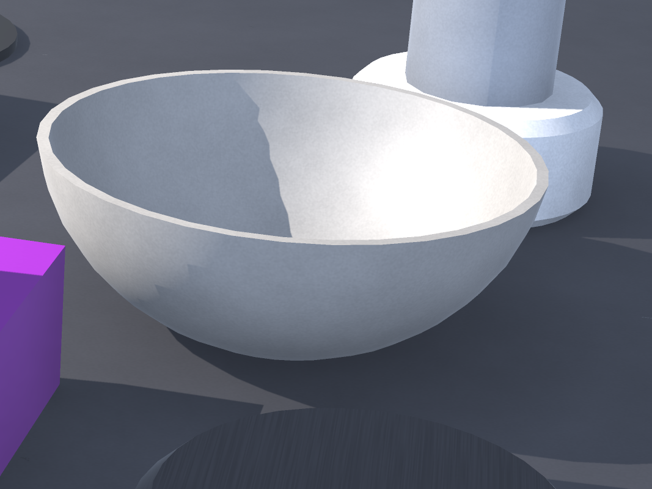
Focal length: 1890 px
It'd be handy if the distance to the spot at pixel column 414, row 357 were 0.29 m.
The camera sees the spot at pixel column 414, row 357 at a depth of 0.48 m.
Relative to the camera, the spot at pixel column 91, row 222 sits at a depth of 0.45 m.
